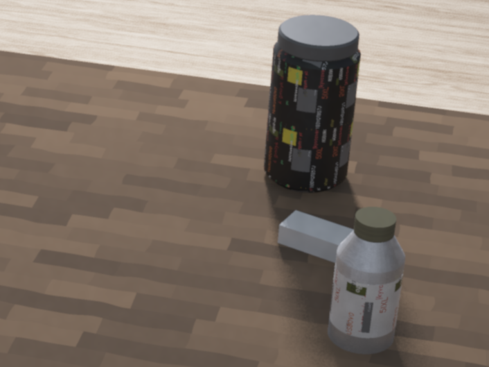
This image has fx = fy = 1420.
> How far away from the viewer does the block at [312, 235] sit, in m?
~1.184 m
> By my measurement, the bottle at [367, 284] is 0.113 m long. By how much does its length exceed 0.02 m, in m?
0.093 m
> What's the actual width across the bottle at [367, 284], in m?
~0.049 m
